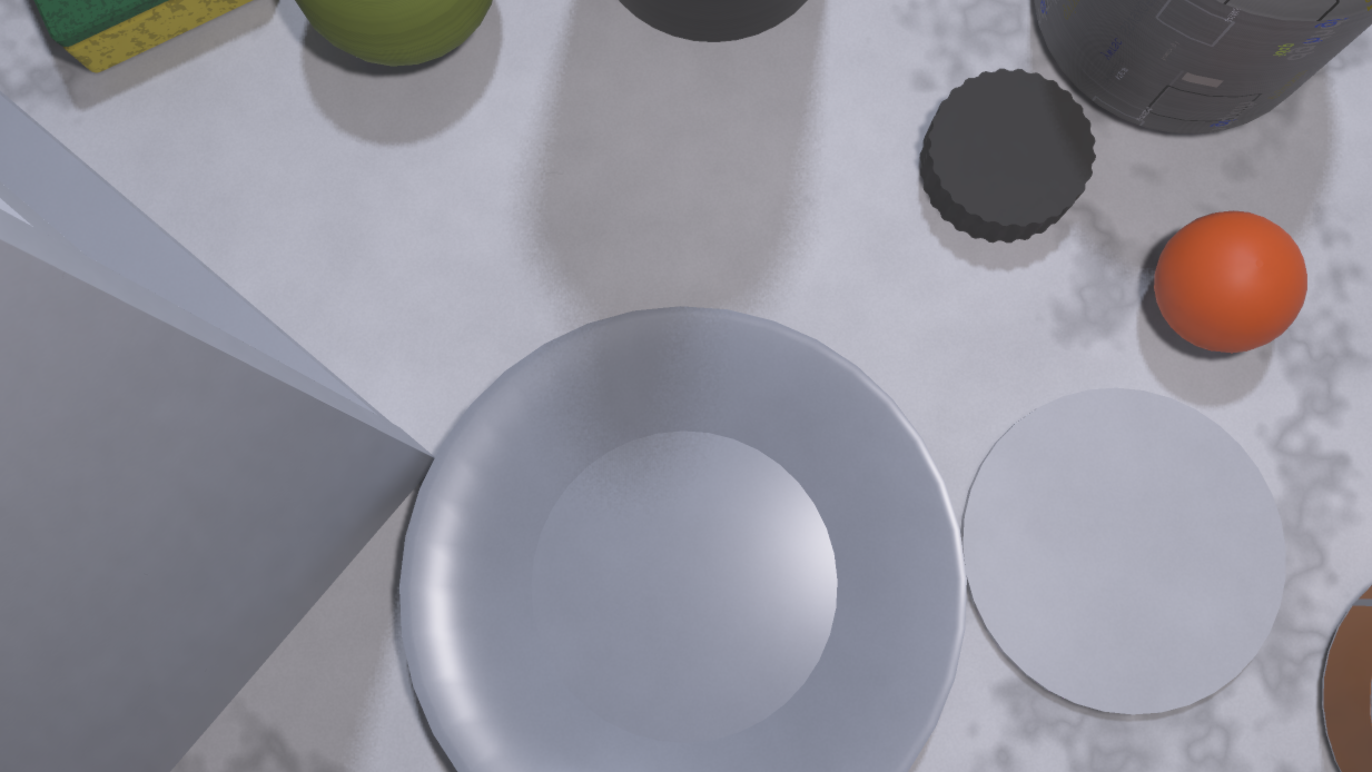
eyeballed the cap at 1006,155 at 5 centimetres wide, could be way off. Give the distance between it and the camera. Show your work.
Actual size ≈ 4.7 cm
Endpoints: (932, 119), (1080, 193)
Size in the image = √((1080 - 932)² + (193 - 119)²) = 165 px
Focal length ≈ 1270 px
Depth = focal length × actual size / size in the image = 1270 × 4.7 / 165 = 36.2 cm
